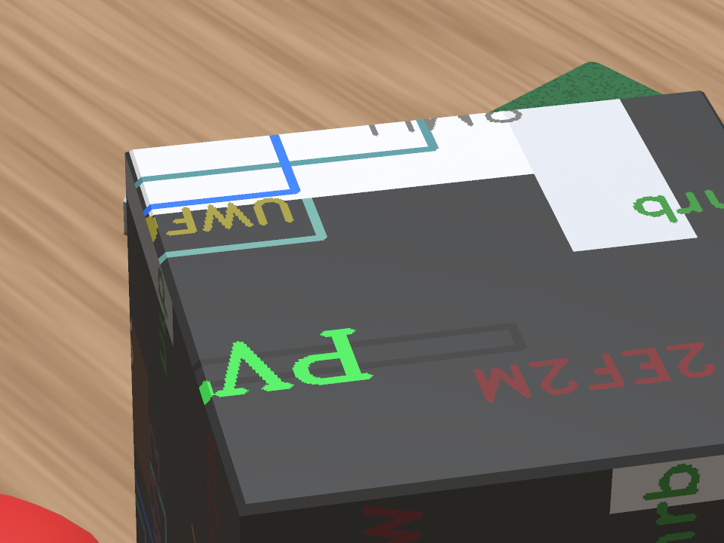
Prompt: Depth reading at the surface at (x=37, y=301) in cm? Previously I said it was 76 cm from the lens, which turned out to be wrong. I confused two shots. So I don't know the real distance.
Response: About 74 cm

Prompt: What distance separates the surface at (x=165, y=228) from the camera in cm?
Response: About 37 cm

